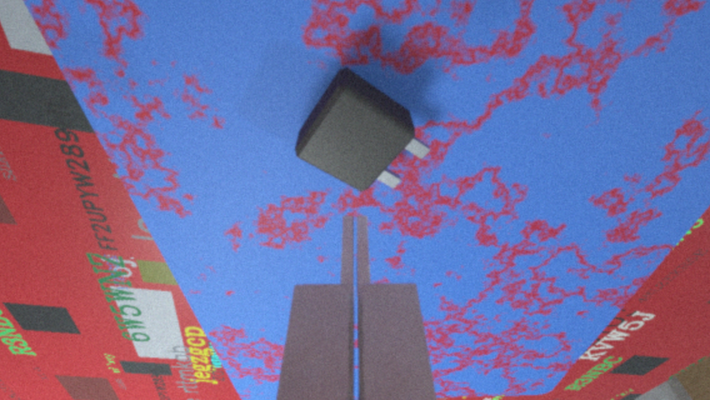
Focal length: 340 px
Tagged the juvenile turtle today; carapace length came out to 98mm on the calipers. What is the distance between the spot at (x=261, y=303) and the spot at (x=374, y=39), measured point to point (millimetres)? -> 209
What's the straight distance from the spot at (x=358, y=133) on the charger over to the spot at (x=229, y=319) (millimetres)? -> 212
